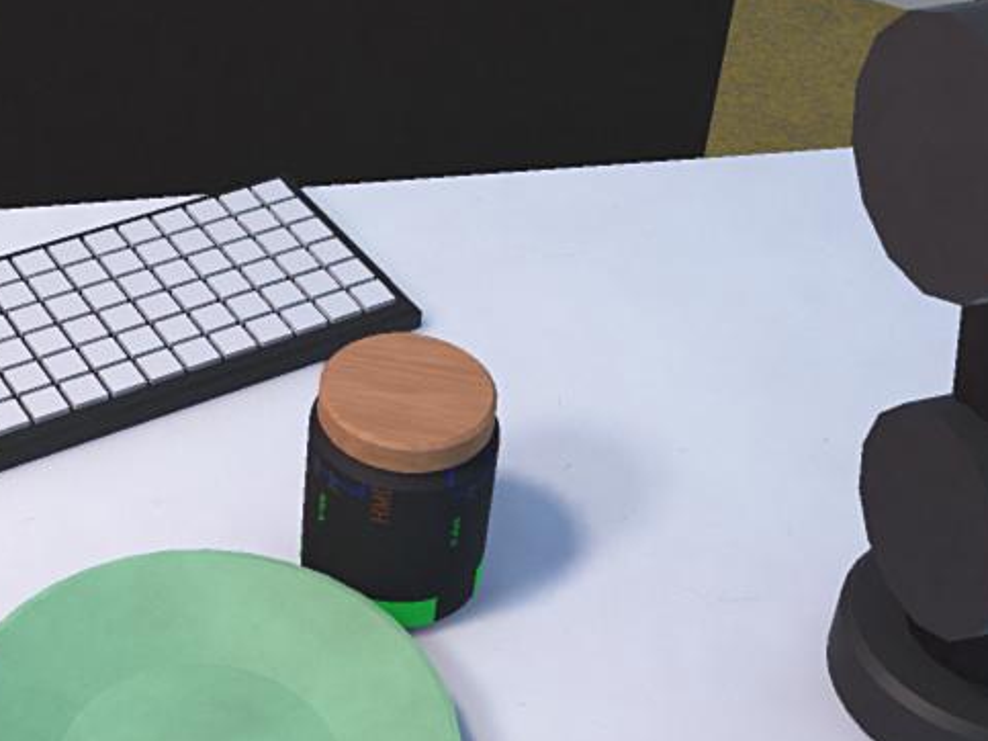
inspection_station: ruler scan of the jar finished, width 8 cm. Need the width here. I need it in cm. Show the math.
Actual size ~ 8.0 cm, as given
Answer: 8.0 cm
